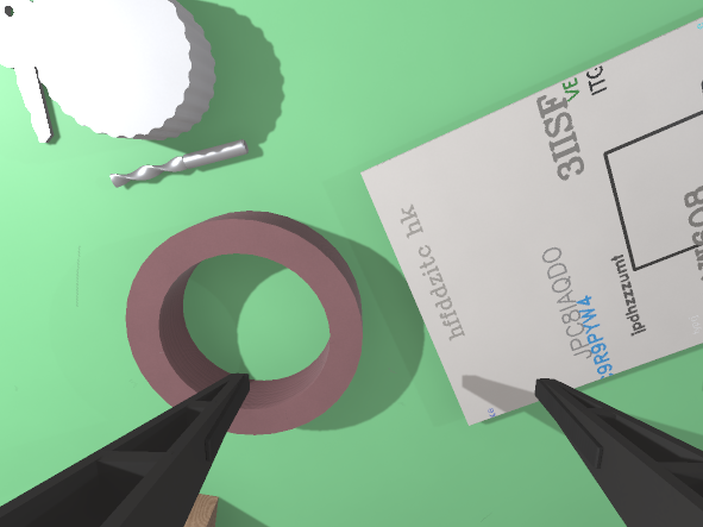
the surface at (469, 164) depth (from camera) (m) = 0.161
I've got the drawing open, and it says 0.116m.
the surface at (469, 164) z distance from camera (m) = 0.116
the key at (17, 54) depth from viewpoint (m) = 0.114
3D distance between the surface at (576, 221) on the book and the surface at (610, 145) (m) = 0.024
